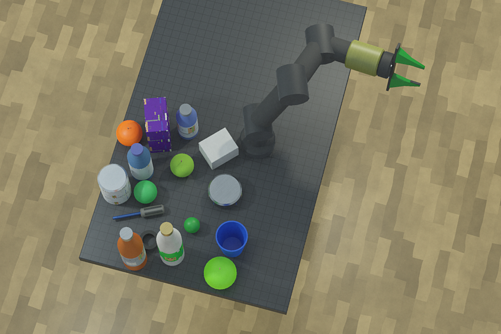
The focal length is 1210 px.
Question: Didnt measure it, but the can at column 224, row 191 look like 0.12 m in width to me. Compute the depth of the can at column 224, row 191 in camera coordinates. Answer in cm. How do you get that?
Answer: True span: about 8.4 cm
Edges: (208, 191), (241, 191)
Span in the image = 241 - 208 = 33 px
Distance = focal length * true span / span in the image = 1210 * 8.4 / 33 = 308.0 cm
